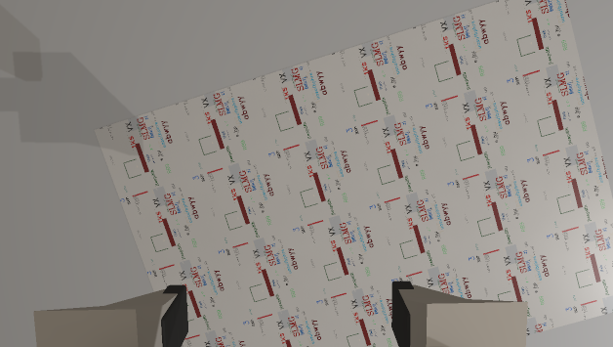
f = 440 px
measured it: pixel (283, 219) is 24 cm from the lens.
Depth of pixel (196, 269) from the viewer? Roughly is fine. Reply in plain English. It's 25 cm away.
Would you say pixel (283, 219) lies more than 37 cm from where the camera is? Nope
